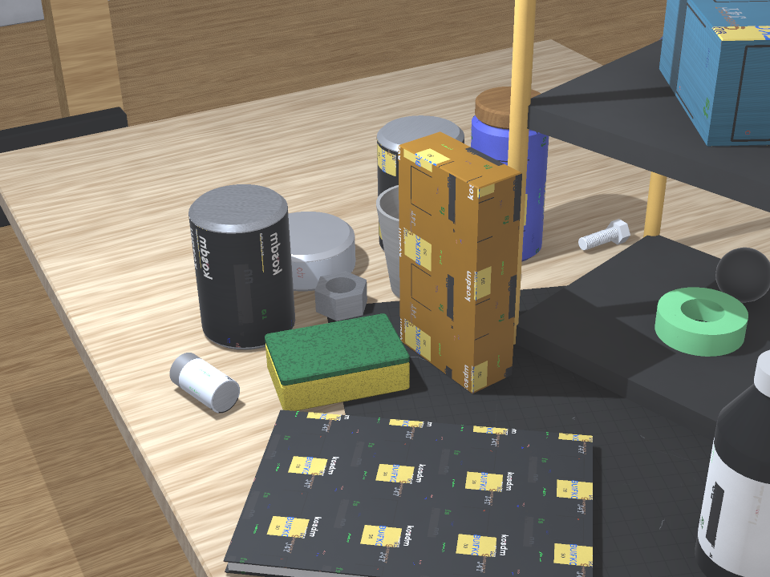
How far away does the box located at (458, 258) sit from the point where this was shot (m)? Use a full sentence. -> The box located at (458, 258) sits 0.783 m from the camera.
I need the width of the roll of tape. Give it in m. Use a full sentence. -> The span of the roll of tape from edge to edge is 0.064 m.
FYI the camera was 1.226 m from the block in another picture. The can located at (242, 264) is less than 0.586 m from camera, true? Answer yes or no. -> No
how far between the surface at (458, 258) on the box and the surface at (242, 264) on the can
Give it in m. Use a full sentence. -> Taking depth into account, the surface at (458, 258) on the box and the surface at (242, 264) on the can are 0.164 m apart.
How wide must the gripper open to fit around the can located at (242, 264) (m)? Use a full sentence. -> The physical width of the can located at (242, 264) comes out to 0.072 m.
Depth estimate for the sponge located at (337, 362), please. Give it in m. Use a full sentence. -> Along the camera's viewing axis, the sponge located at (337, 362) is 0.81 m out.
